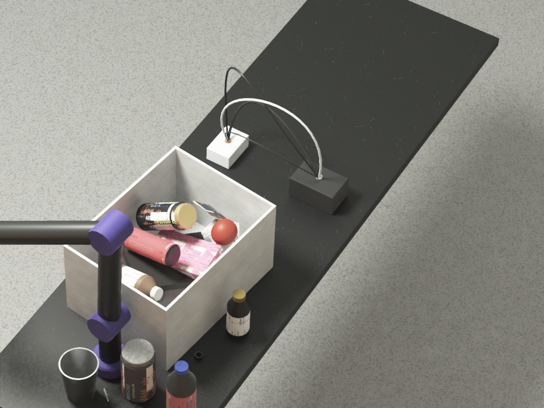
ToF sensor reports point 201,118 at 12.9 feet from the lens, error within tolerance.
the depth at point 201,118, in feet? 12.9
